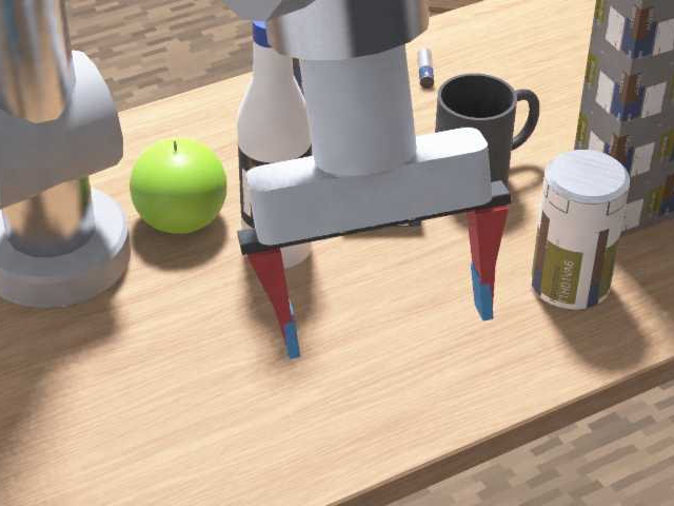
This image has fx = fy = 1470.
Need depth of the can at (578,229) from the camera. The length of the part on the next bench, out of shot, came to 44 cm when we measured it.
The can at (578,229) sits about 115 cm away.
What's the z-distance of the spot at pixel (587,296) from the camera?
The camera is 120 cm from the spot at pixel (587,296).
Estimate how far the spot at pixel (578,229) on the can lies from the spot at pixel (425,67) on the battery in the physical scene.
It's about 35 cm.
